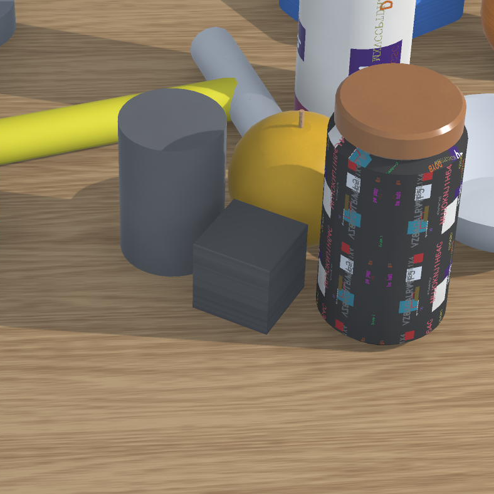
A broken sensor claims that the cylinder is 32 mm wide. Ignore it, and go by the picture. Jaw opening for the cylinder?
53 mm
